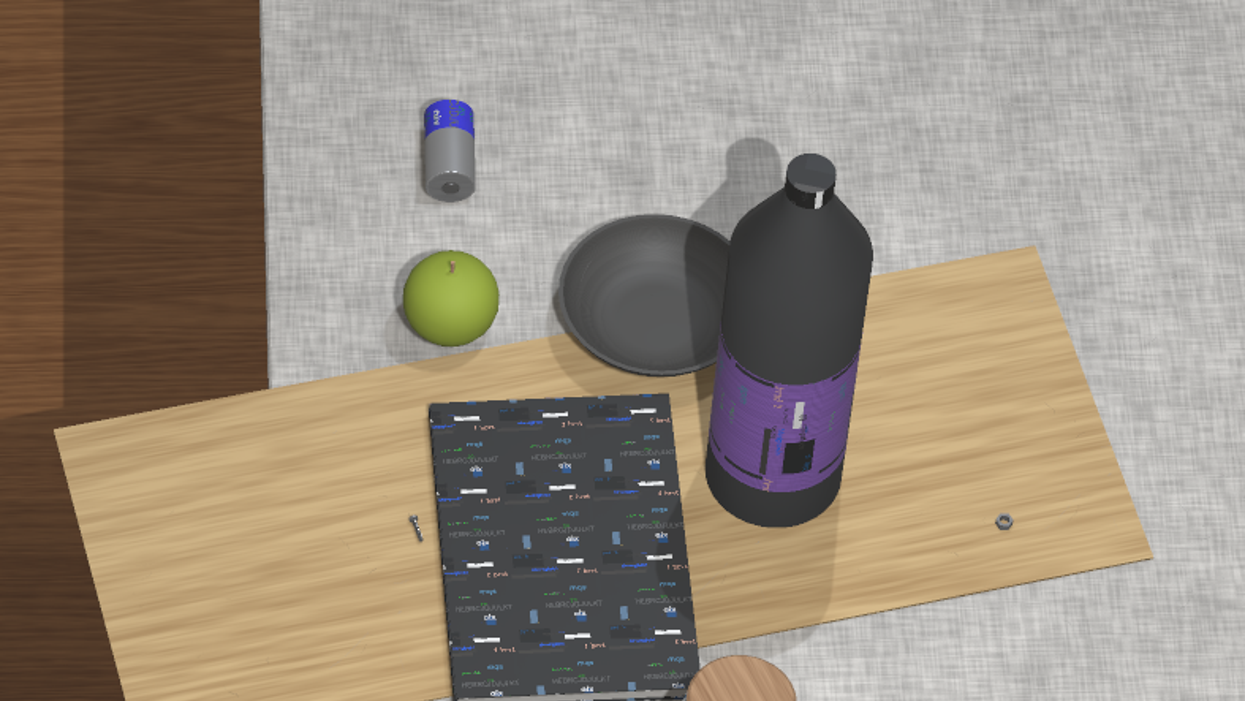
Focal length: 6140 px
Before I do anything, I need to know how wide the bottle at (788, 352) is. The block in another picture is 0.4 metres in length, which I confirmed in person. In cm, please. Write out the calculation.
Distance ≈ 377.5 cm
Edge pixels: (720, 331), (860, 349)
Span in pixels = √((860 - 720)² + (349 - 331)²) = 141 px
Physical span = distance × span in pixels / focal length = 377.5 × 141 / 6140 = 8.7 cm
